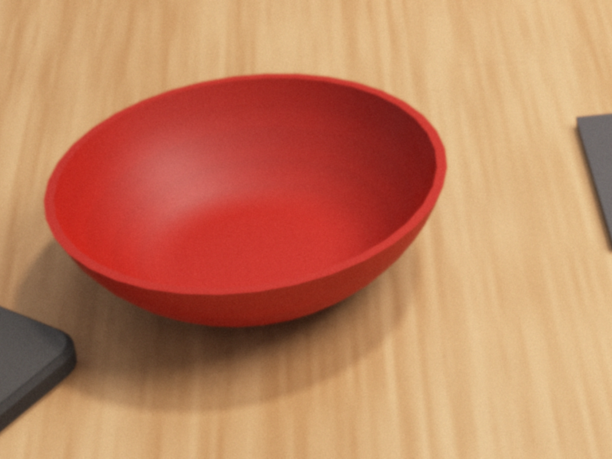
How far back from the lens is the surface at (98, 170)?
22.6 inches
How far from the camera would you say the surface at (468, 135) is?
24.2 inches
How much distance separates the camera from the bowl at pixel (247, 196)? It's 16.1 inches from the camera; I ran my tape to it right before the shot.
16.1 inches
